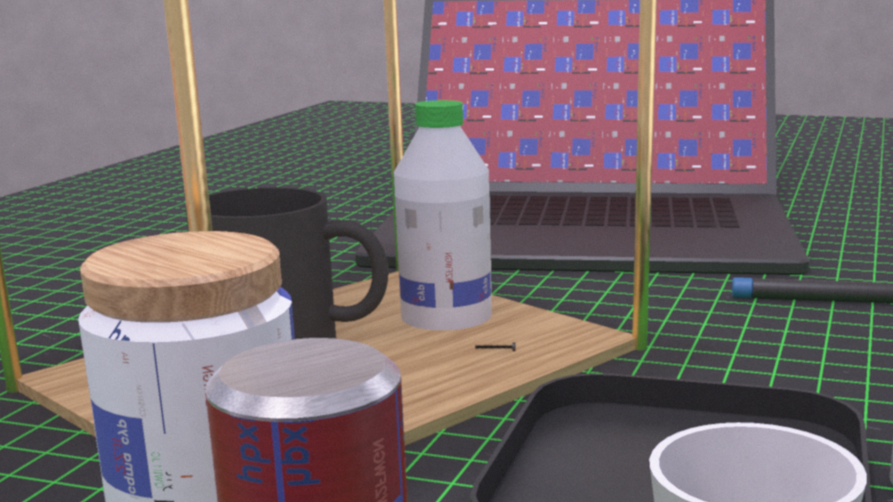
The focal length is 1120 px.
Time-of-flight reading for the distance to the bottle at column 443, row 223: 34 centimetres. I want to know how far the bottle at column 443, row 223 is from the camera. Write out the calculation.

Depth = 34.0 cm, as given
Answer: 34.0 cm
